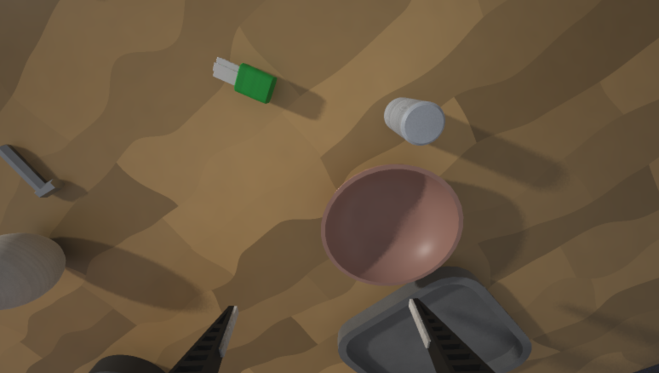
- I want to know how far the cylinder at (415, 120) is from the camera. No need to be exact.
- 12 cm
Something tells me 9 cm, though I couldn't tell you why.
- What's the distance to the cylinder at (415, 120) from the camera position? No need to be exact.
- 12 cm
